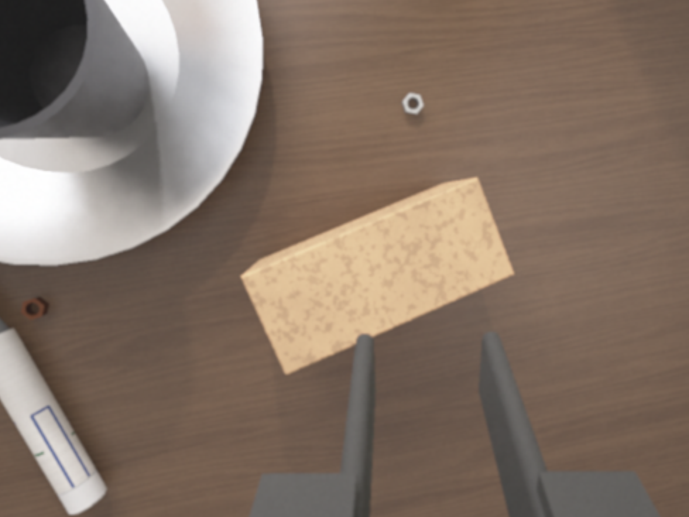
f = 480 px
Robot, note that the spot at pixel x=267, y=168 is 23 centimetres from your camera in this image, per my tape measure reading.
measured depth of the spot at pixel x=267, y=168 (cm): 23
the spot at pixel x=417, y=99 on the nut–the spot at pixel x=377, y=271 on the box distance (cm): 9
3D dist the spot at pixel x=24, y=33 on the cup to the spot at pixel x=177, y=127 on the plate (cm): 7
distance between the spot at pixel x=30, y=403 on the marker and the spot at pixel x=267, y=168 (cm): 14
